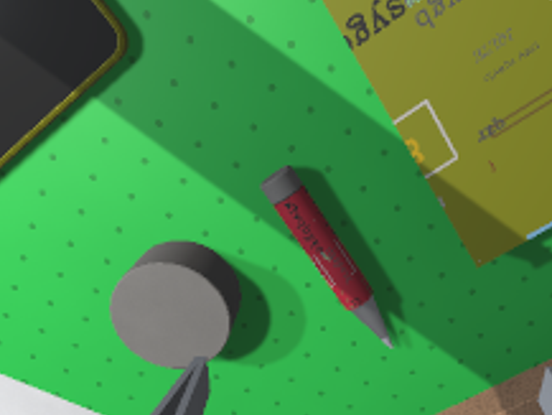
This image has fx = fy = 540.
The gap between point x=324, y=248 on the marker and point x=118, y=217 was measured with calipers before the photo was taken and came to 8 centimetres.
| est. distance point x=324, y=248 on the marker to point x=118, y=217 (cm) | 8 |
